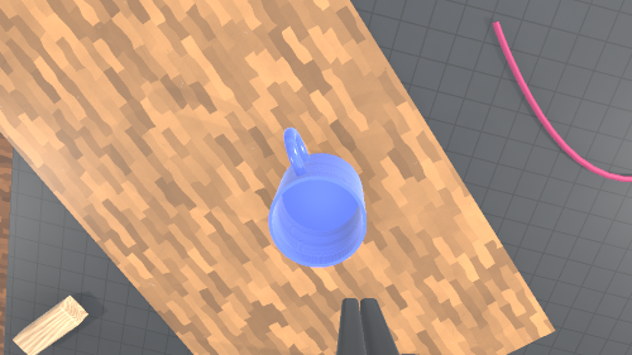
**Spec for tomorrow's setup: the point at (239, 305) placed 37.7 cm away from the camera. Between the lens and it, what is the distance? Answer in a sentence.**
In camera coordinates, the point at (239, 305) has a depth of 50.4 cm.

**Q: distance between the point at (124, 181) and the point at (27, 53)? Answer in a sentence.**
The point at (124, 181) and the point at (27, 53) are 14.4 cm apart.

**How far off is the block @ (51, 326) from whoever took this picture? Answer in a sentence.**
The depth at the block @ (51, 326) is 50 cm.

